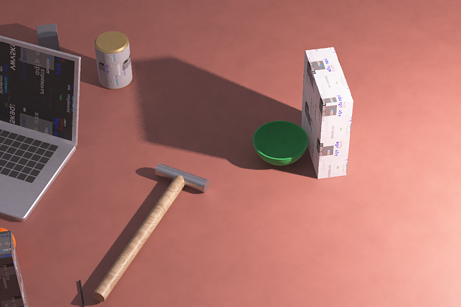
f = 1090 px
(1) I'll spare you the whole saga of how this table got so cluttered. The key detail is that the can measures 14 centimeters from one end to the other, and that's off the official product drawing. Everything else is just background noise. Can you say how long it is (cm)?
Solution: 14
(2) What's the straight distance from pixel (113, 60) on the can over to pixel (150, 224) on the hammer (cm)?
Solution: 47
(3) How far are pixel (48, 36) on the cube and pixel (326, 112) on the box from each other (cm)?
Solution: 81
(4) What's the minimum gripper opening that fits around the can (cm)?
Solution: 8
